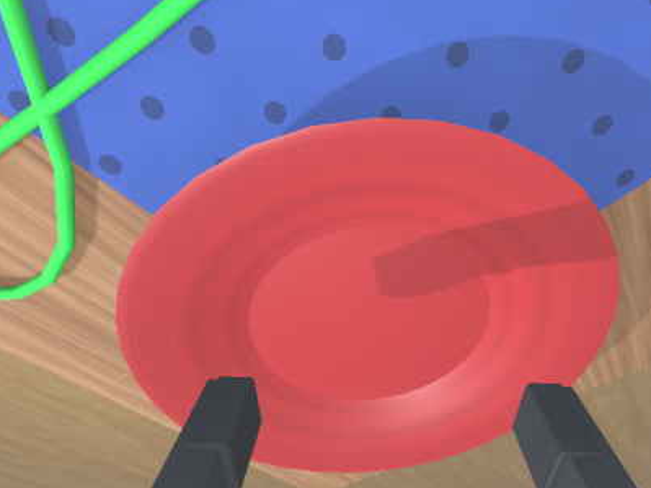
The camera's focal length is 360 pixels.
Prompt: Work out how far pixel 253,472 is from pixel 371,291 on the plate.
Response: 173 cm

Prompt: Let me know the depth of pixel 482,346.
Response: 13.6 cm

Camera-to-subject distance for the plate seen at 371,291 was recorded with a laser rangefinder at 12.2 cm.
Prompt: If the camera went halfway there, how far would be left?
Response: 6.1 cm

